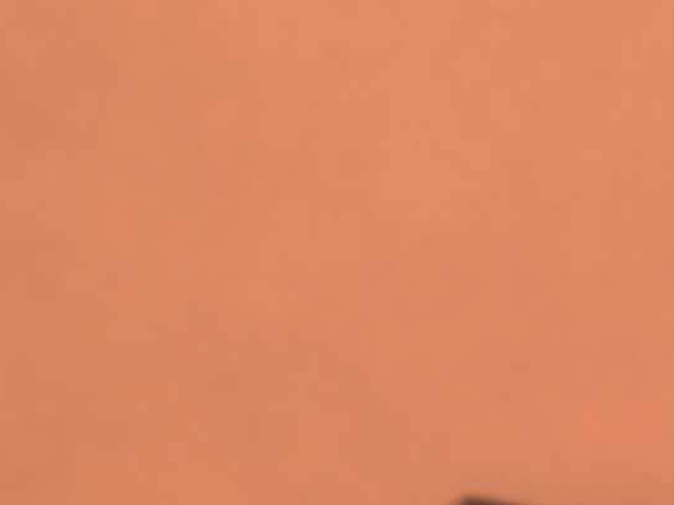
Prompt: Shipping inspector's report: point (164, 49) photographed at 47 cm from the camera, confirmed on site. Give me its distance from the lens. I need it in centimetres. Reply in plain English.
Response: It's 47 cm away.

